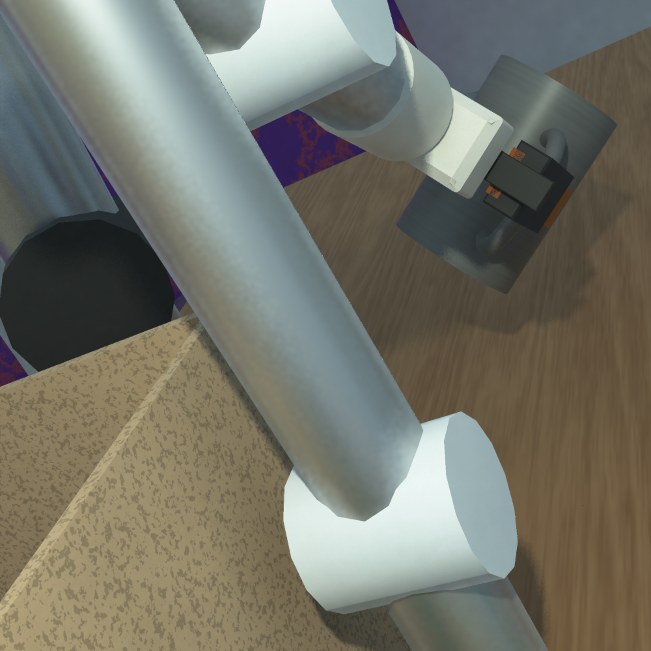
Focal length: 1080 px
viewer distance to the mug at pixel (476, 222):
0.605 metres
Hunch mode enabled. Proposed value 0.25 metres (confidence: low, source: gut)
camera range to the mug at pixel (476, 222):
0.605 metres
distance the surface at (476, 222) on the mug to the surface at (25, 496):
0.285 metres
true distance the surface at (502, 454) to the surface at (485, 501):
0.299 metres
